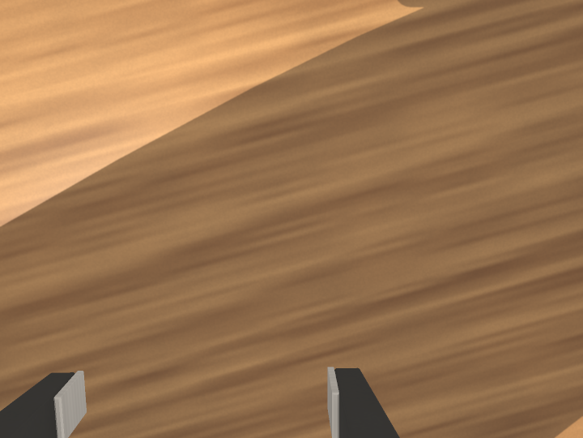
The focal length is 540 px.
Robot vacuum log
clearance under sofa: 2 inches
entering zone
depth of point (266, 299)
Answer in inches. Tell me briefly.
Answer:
Somewhere near 7 inches.
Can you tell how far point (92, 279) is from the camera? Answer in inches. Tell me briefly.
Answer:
Estimated at 7 inches.
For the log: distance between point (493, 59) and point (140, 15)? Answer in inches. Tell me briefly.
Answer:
Around 4 inches.
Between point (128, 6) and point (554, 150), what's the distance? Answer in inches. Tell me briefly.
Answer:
~6 inches
